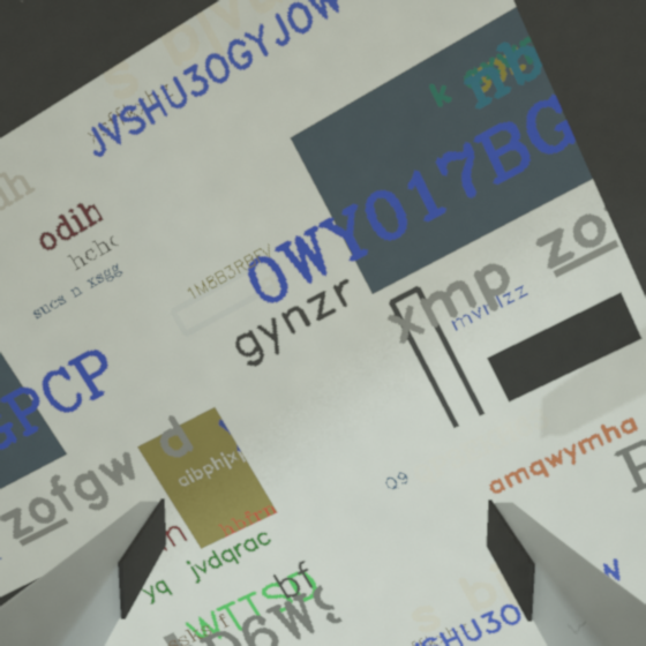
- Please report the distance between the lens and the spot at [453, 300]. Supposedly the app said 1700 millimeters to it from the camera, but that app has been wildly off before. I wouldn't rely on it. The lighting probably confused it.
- about 136 millimeters
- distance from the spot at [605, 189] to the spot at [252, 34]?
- about 94 millimeters
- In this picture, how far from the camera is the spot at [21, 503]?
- about 152 millimeters
